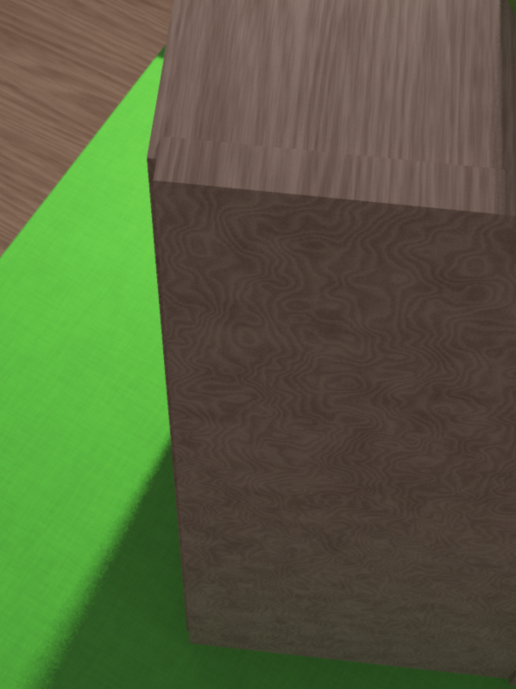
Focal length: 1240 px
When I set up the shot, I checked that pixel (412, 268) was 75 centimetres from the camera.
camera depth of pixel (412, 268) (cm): 75
